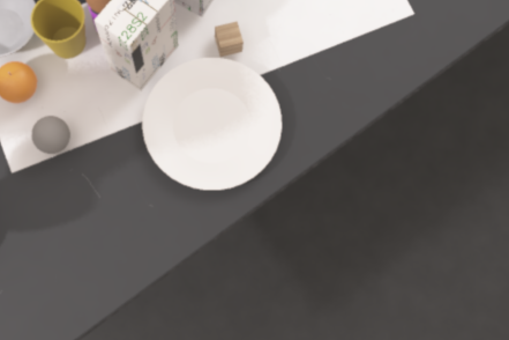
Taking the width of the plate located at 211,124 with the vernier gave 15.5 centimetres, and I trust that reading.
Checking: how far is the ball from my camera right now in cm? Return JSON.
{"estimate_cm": 79.8}
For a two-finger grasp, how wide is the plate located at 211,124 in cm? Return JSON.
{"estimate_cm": 15.5}
